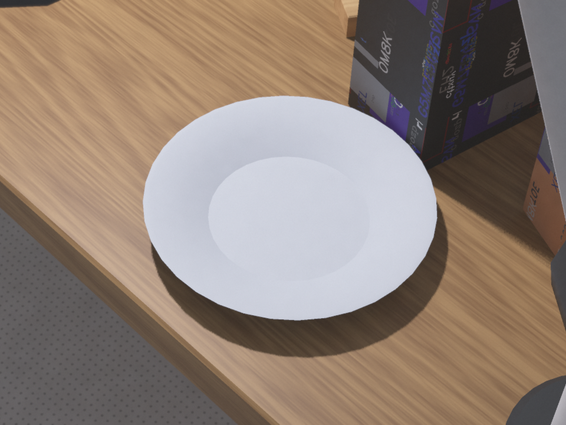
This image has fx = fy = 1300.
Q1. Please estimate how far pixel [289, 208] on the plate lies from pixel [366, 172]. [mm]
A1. 46

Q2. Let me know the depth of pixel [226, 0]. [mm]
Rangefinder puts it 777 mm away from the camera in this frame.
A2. 777

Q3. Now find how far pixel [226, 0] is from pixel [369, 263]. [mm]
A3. 217

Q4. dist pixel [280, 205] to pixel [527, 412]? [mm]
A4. 177

